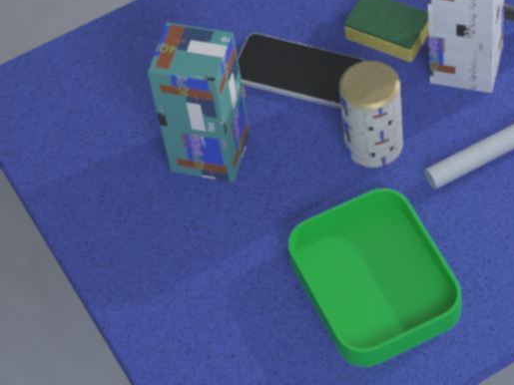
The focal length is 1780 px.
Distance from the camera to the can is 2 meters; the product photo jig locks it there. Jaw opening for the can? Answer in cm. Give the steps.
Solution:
Depth ≈ 200.0 cm, as given
Edges: (342, 115), (401, 112)
Apparent size = √((401 - 342)² + (115 - 112)²) = 59 px
Real size = depth × apparent size / focal length = 200.0 × 59 / 1780 = 6.6 cm
